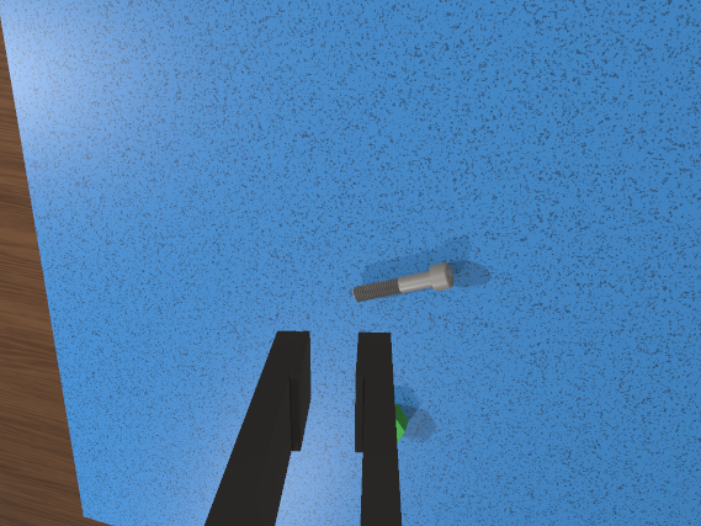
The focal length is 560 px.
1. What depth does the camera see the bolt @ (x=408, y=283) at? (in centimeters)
26
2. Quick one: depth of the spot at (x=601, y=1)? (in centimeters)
21
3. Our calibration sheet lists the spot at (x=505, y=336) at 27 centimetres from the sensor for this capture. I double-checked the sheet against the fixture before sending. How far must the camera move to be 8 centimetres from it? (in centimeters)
19
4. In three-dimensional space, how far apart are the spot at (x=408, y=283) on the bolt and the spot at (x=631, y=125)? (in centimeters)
12
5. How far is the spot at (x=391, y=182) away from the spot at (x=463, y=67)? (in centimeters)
6
